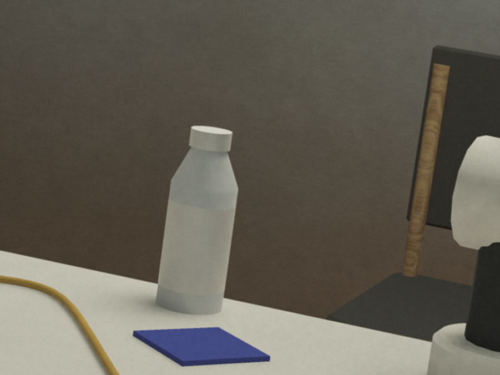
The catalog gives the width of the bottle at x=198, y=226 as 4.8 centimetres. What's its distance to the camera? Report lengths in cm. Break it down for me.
True size = 4.8 cm (your figure)
Edges: (166, 216), (232, 225)
Size in the image = sqrt((232 - 166)^2 + (225 - 216)^2) = 67 px
Focal length ≈ 1580 px
Depth = focal length * true size / size in the image = 1580 * 4.8 / 67 = 113.2 cm
